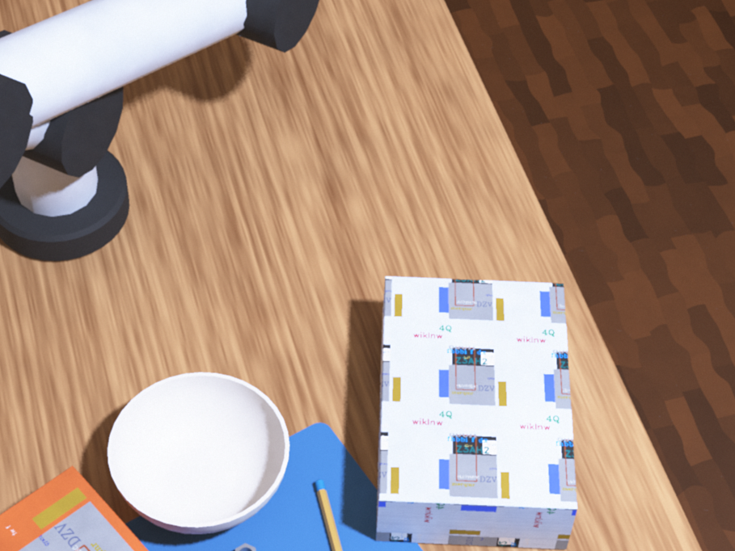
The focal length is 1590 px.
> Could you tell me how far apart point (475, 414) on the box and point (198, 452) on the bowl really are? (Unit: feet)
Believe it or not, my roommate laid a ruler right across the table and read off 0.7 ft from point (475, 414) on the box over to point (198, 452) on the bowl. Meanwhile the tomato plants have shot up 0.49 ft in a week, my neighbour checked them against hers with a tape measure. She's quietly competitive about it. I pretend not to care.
It's 0.7 ft.
